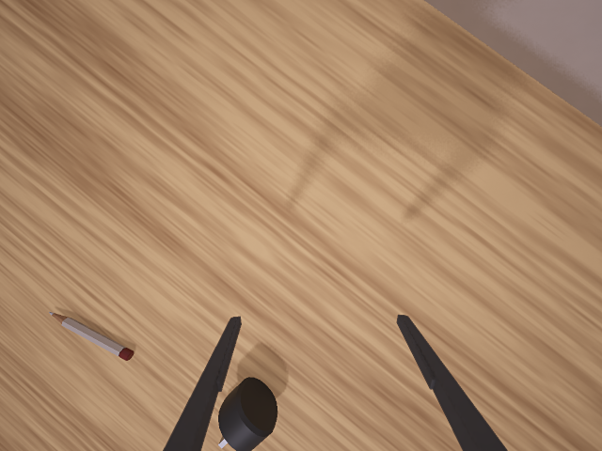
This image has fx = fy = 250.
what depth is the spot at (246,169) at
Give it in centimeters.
I'd estimate 21 cm.
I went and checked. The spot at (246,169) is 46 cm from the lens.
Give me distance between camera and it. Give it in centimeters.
Depth: 46 cm.
